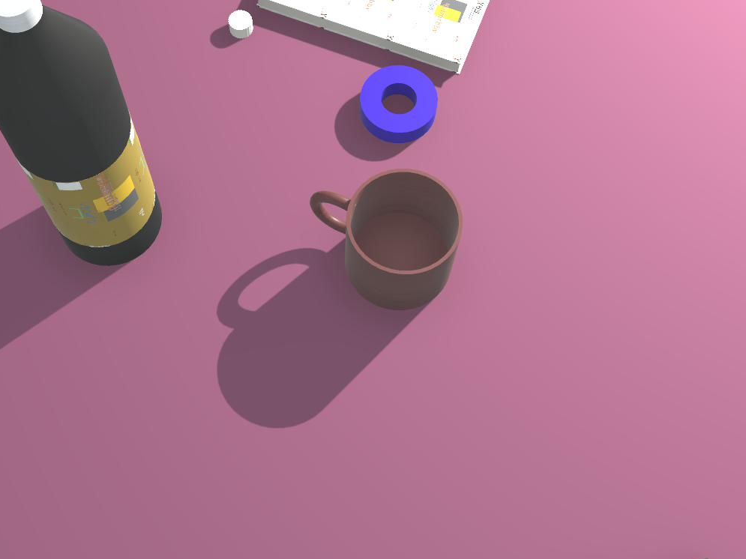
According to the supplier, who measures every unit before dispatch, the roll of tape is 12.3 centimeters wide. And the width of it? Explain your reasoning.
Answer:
Real size: about 12.3 cm (from the question)
So the width is 12.3 cm.
